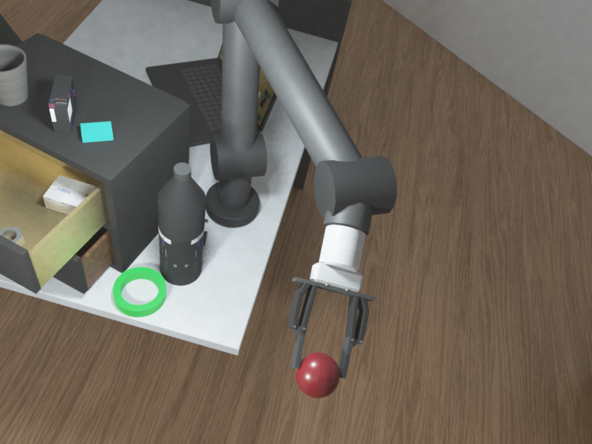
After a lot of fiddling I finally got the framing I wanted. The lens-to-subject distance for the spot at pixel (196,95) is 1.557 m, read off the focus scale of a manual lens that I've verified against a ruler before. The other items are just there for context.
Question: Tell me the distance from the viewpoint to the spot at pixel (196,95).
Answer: I'll go with the given 1.557 m.

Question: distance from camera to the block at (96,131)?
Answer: The camera is 1.008 m from the block at (96,131).

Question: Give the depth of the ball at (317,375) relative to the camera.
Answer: That's 0.813 m.

